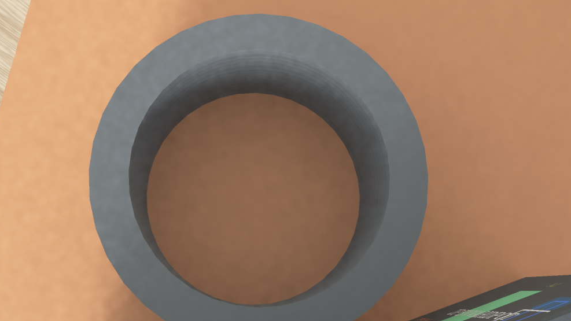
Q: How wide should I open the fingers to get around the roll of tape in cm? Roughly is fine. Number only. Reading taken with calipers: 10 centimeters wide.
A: 10
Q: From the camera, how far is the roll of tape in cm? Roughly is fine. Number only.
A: 24
